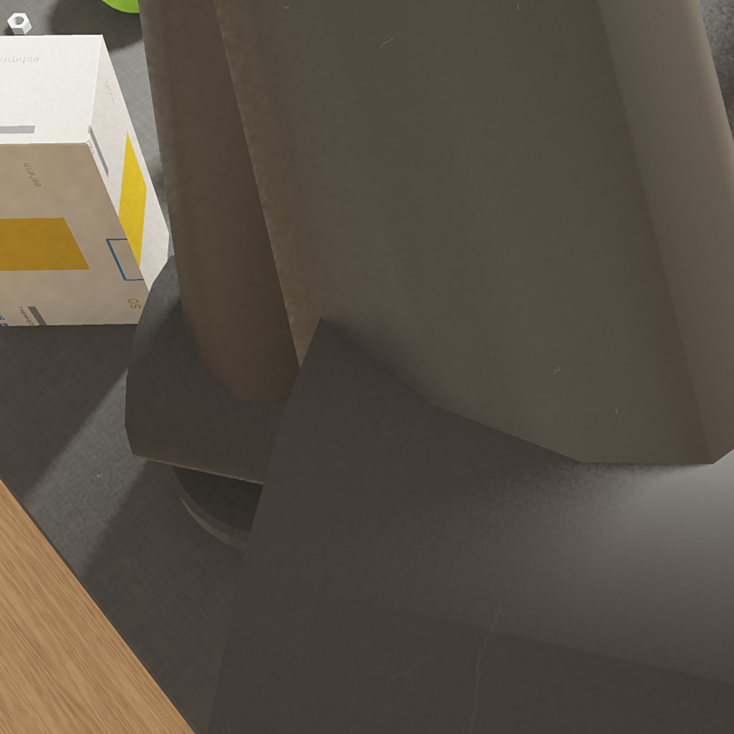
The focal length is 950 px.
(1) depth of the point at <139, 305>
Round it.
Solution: ~56 centimetres
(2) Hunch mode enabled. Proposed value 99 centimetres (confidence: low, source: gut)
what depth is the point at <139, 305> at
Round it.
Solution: ~56 centimetres
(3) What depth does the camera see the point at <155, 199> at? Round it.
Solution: ~56 centimetres
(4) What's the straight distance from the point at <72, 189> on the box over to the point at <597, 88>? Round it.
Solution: ~36 centimetres
